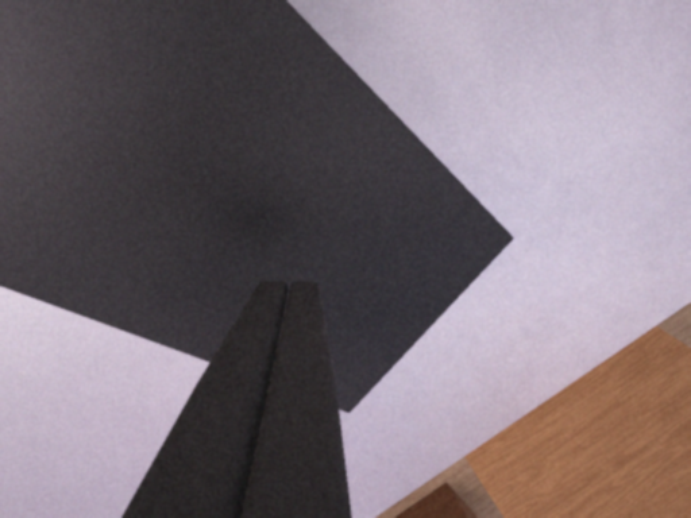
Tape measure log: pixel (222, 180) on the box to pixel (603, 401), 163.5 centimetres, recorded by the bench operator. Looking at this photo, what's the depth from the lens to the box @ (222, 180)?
10 centimetres

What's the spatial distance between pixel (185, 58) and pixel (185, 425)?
7.3 centimetres

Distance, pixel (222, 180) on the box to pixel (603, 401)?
163.5 centimetres

